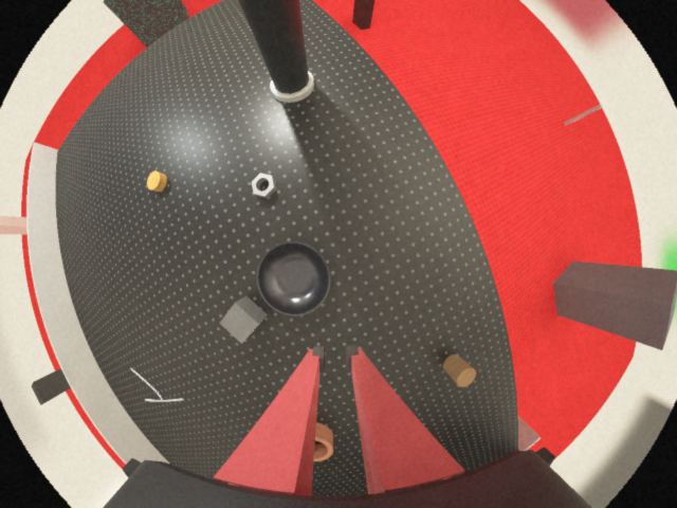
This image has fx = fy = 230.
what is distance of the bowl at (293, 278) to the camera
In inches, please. About 15.6 inches.
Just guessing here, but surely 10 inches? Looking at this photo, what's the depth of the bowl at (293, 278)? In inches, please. Somewhere near 15.6 inches.
